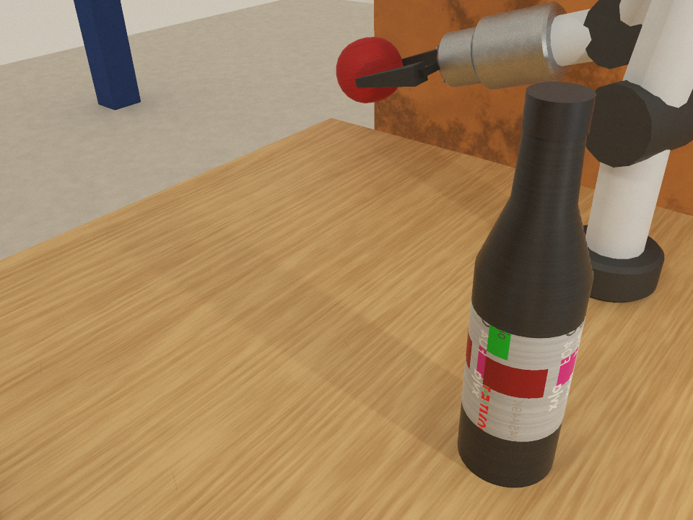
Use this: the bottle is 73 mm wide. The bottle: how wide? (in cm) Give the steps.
Real size = 7.3 cm, as given
So the width is 7.3 cm.
